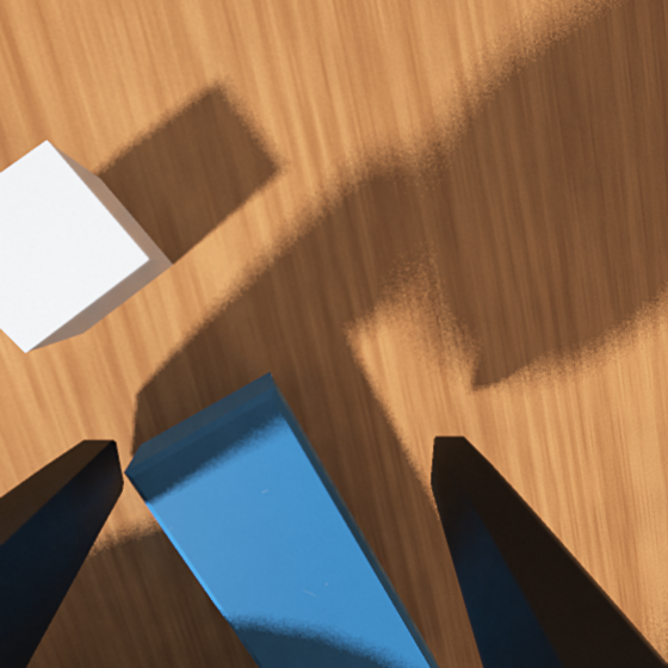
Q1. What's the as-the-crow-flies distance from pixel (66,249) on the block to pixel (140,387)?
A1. Estimated: 41 mm.

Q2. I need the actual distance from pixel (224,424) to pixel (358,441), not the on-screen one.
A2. Straight line: 41 mm.

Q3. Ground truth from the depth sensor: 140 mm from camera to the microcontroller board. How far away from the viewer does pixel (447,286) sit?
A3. About 119 mm.

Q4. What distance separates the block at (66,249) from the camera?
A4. It's 74 mm away.

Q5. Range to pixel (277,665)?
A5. Maybe 101 mm.

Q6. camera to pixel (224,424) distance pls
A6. Its depth is about 92 mm.

